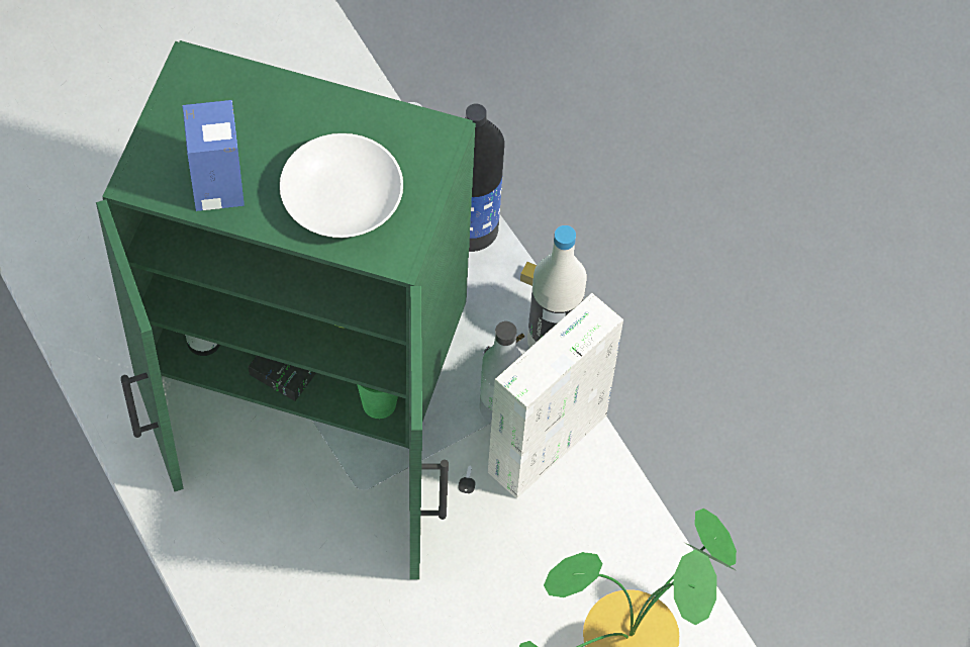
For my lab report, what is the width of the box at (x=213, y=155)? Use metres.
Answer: 0.06 meters
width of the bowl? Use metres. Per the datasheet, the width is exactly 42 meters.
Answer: About 0.16 meters, going by the photo. Is 42 meters a typo?
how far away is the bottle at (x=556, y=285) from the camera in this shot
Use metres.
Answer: 3.17 meters
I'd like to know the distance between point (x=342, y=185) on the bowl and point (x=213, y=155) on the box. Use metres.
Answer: 0.2 meters
